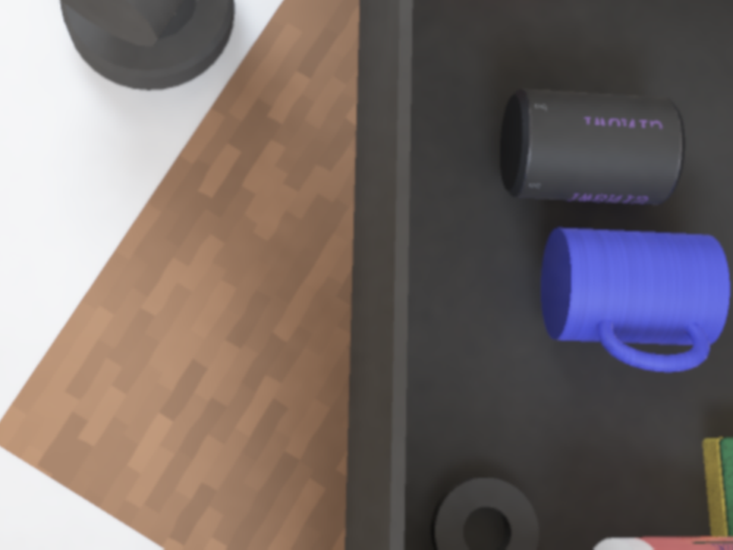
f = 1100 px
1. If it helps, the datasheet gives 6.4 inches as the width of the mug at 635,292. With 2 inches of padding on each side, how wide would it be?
10.4 inches
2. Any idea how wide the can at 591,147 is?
3.8 inches
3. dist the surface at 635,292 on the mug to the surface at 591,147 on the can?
5.2 inches
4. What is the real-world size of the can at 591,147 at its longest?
6.5 inches
